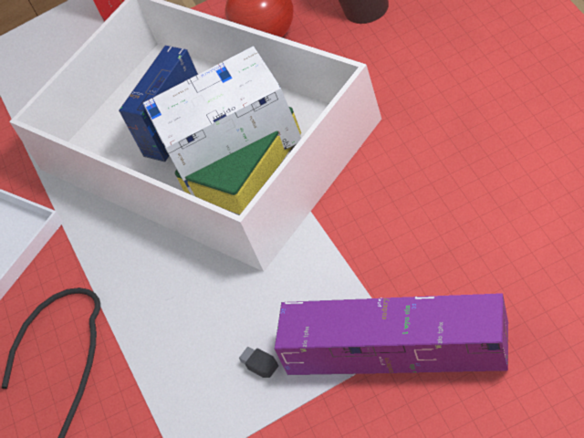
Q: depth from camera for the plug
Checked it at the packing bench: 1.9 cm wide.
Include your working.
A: Physical size = 1.9 cm, as given
Endpoints: (253, 371), (264, 351)
Apparent size = √((264 − 253)² + (371 − 351)²) = 23 px
Focal length ≈ 1140 px
Depth = focal length × physical size / apparent size = 1140 × 1.9 / 23 = 94.2 cm
